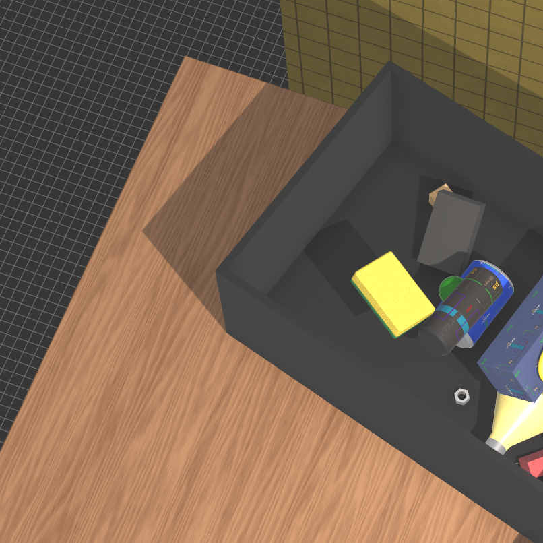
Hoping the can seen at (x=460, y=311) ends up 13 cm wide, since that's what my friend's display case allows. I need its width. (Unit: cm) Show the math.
Distance ≈ 329.2 cm
Edges: (446, 298), (474, 323)
Size in the image = √((474 − 446)² + (323 − 298)²) = 38 px
Focal length ≈ 2400 px
True size = distance × size in the image ÷ focal length = 329.2 × 38 ÷ 2400 = 5.2 cm
